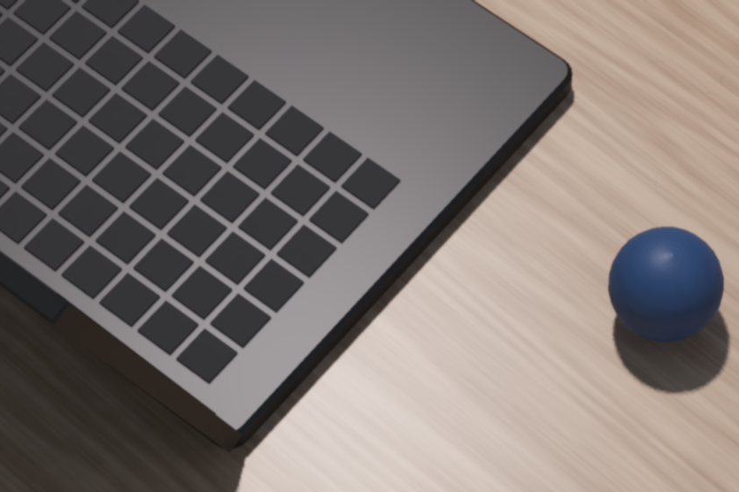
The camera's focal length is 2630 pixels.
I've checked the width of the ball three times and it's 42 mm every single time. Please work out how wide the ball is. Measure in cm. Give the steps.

True size ≈ 4.2 cm, as given
So the width is 4.2 cm.
